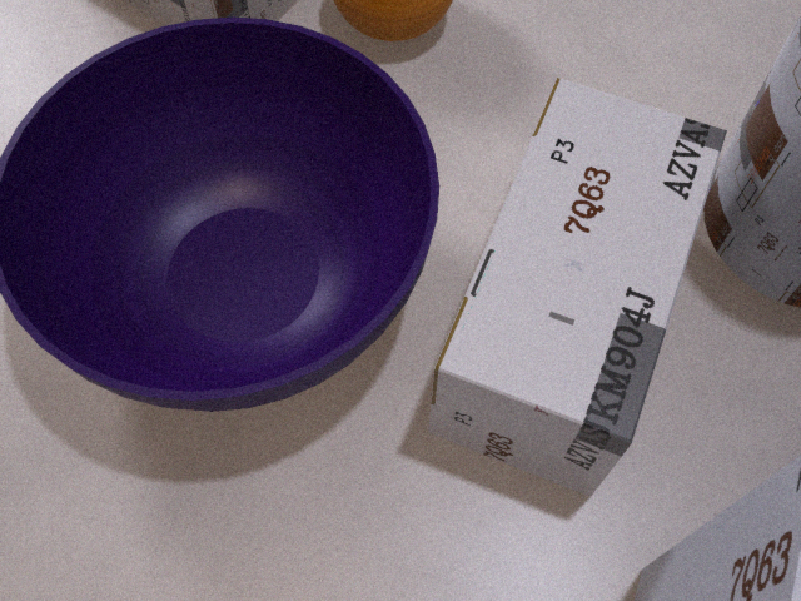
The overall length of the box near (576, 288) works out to 0.145 m.
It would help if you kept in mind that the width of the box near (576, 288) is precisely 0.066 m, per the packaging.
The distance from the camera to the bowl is 0.396 m.
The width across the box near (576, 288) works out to 0.066 m.
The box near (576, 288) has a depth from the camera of 0.306 m.
